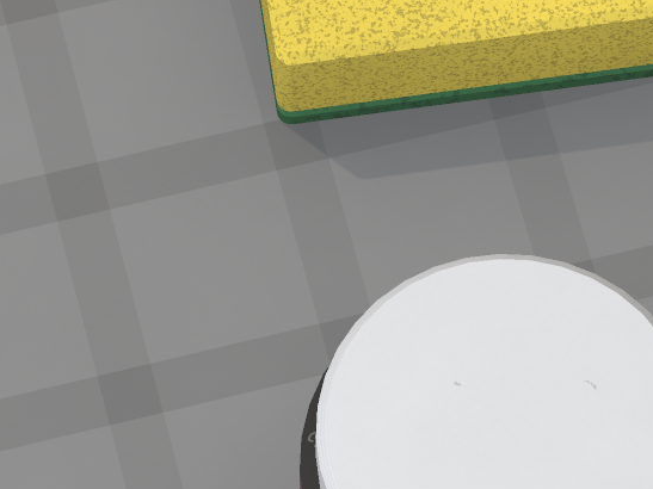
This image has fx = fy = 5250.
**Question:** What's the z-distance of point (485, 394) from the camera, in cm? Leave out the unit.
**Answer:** 106

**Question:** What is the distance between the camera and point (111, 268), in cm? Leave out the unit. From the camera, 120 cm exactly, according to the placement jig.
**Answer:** 120

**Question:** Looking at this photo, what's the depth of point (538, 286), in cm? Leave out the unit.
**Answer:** 107

